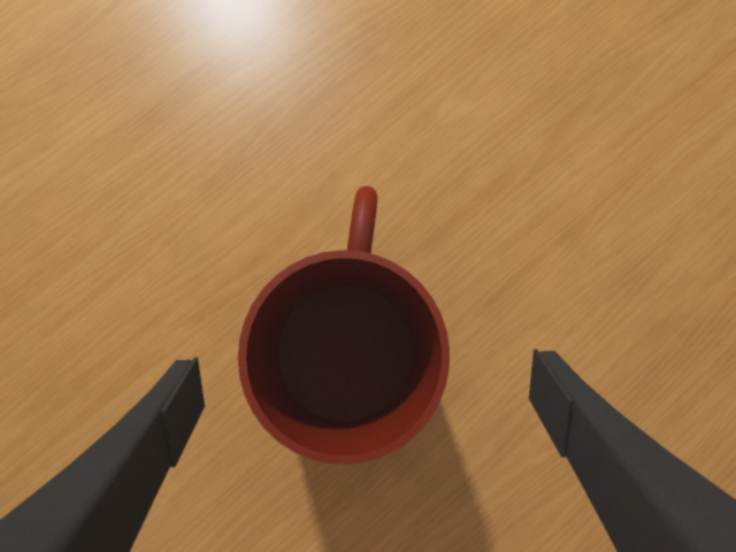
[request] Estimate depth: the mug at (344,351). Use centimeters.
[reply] 27.1
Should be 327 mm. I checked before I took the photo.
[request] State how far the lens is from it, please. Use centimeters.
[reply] 32.7
